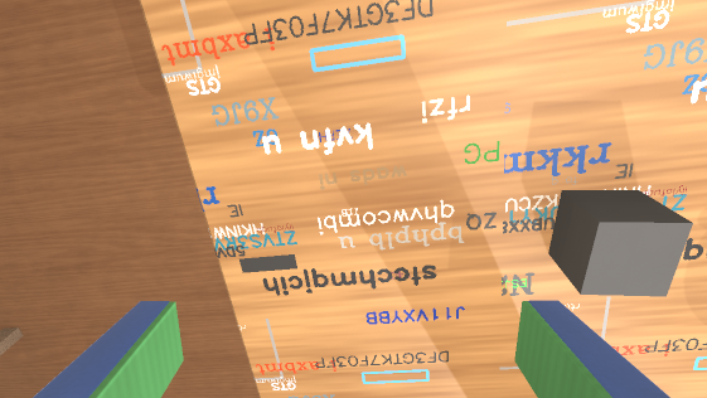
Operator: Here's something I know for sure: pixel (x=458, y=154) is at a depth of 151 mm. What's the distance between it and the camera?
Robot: 151 mm
